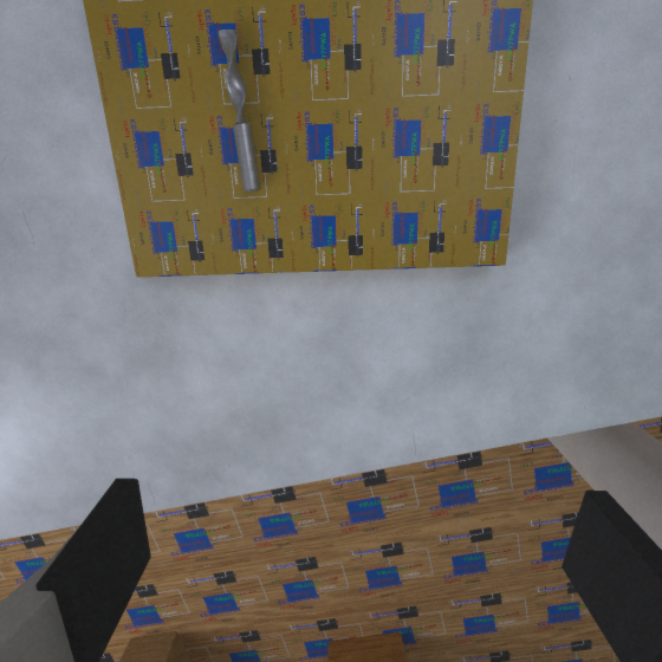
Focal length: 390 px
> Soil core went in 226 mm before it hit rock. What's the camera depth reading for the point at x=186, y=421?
305 mm
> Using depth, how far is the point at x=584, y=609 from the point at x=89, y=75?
1923 mm
